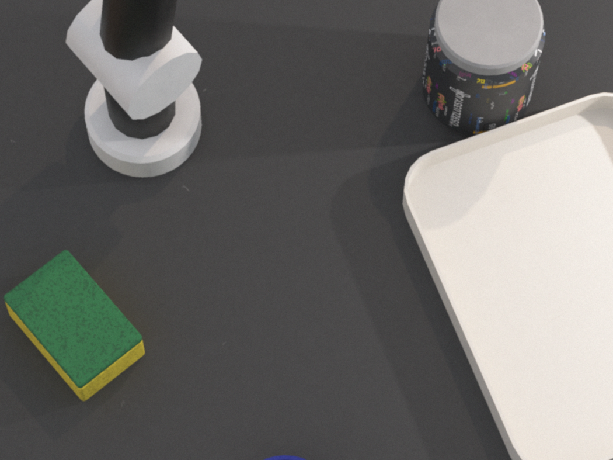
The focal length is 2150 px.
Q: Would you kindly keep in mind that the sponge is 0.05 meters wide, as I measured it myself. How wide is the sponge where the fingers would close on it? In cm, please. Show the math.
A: Physical size = 5.0 cm (from the question)
So the width is 5.0 cm.
